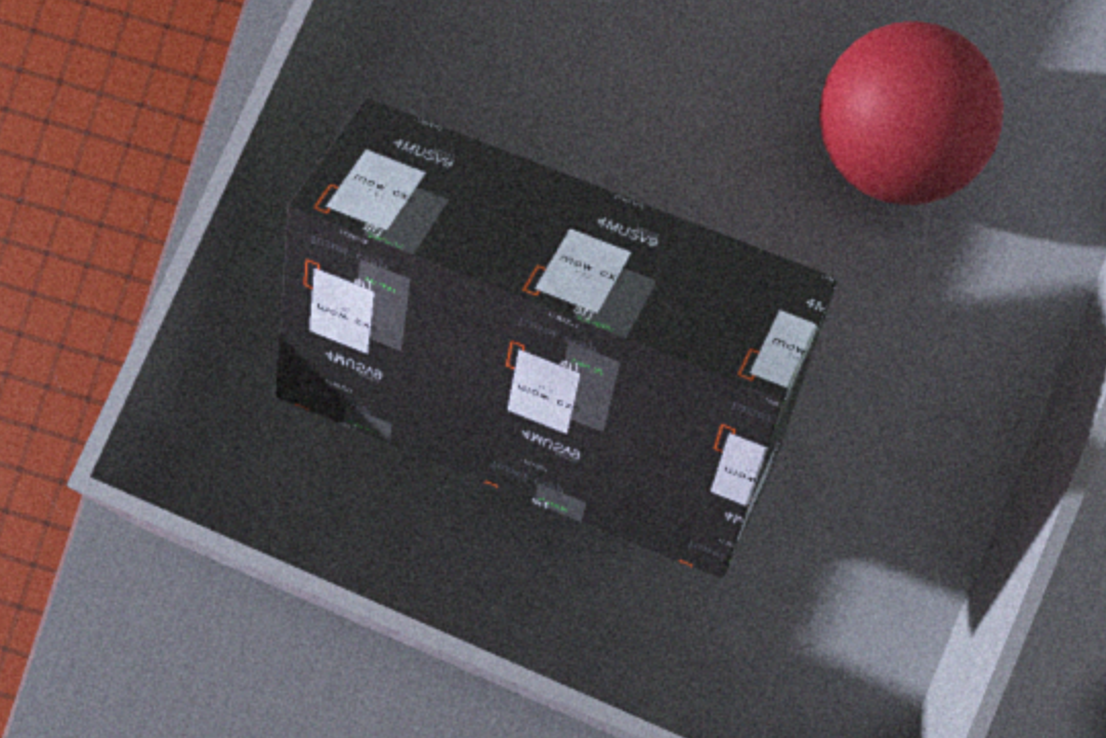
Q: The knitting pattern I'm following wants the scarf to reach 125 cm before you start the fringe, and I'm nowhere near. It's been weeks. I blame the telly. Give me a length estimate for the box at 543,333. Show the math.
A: Depth ≈ 68.7 cm
Opposite edges: (286, 238), (785, 430)
Apparent size = √((785 - 286)² + (430 - 238)²) = 535 px
Focal length ≈ 2200 px
Real size = depth × apparent size / focal length = 68.7 × 535 / 2200 = 16.7 cm
